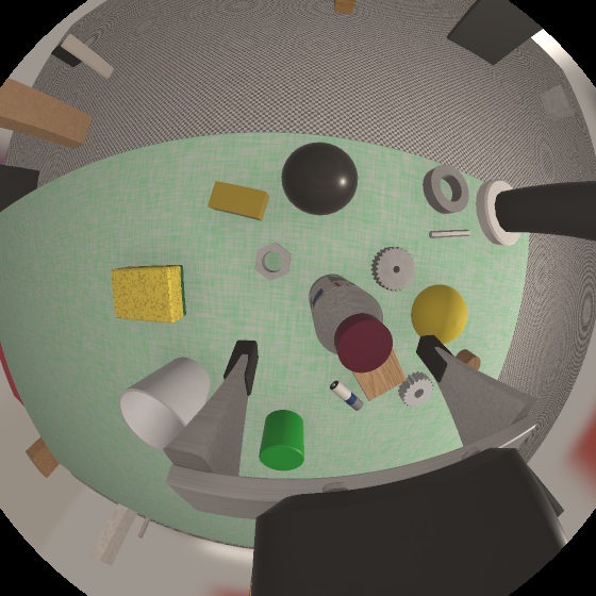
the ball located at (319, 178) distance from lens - 0.15 m
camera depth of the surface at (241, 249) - 0.225 m
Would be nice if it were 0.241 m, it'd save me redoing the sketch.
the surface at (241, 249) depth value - 0.225 m
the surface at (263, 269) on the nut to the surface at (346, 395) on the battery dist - 0.171 m
